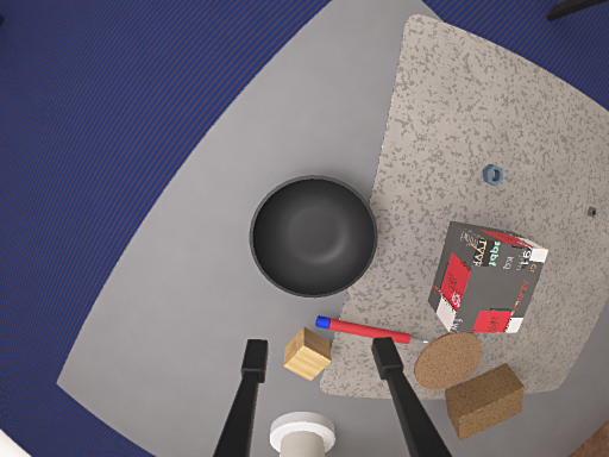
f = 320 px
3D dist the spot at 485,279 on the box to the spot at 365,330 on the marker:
5.4 inches.
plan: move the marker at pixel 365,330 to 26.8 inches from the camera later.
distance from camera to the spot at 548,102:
10.2 inches.
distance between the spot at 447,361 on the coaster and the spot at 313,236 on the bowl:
9.3 inches.
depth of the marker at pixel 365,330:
12.6 inches.
